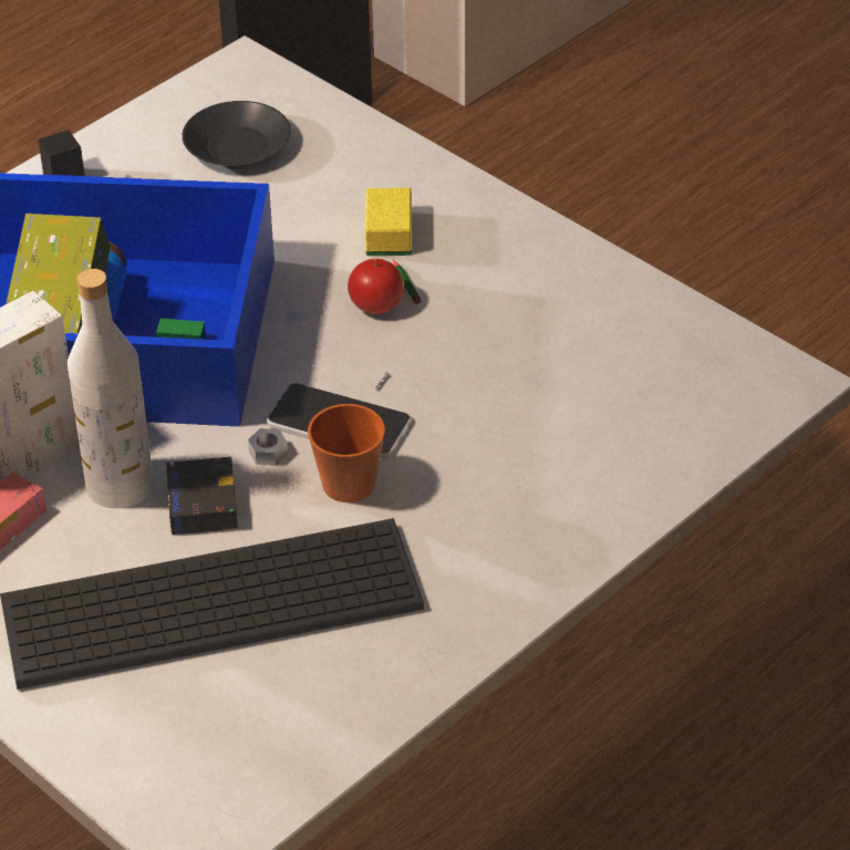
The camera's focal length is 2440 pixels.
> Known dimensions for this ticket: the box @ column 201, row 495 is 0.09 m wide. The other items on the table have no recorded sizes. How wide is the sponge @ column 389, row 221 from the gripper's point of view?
About 0.07 m.
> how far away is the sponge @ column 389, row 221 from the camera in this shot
About 3.77 m.
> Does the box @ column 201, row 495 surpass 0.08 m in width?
Yes.
